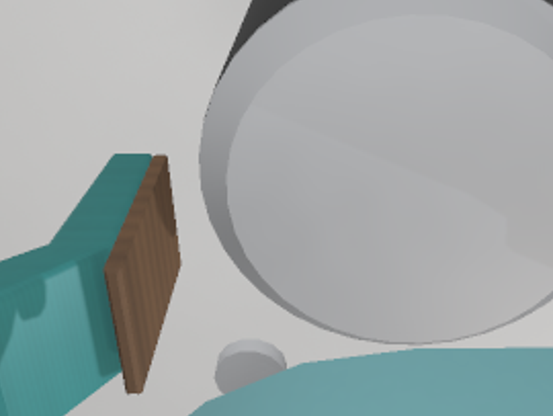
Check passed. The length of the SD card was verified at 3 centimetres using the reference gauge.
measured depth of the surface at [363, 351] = 28 centimetres
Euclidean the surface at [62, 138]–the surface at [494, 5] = 19 centimetres
